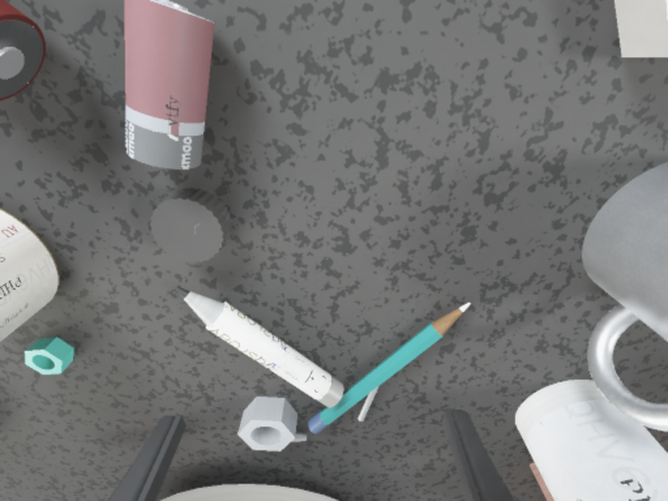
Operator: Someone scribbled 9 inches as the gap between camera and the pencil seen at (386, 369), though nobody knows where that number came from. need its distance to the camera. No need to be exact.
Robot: 8 inches
